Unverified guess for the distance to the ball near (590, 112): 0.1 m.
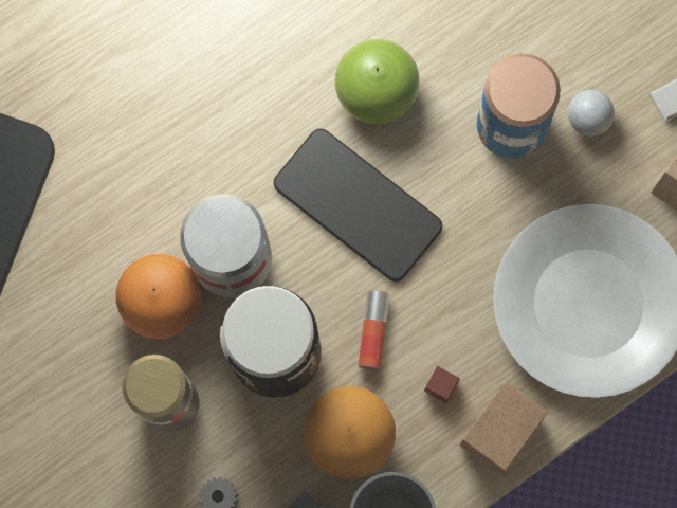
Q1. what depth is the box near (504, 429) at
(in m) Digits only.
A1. 1.55

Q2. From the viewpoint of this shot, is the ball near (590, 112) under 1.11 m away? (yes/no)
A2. No

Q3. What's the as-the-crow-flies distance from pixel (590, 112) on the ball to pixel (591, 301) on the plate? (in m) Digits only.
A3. 0.17

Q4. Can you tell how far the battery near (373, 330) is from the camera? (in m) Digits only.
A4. 1.6

